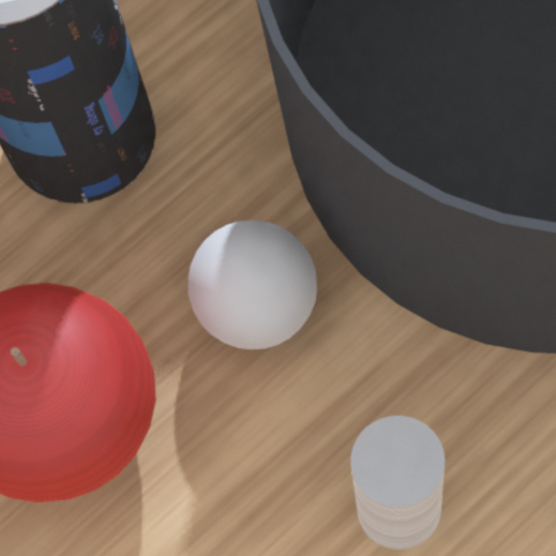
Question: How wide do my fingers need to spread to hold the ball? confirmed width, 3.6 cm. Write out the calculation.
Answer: Real size = 3.6 cm (given)
There's nothing to calculate: the width is 3.6 cm.
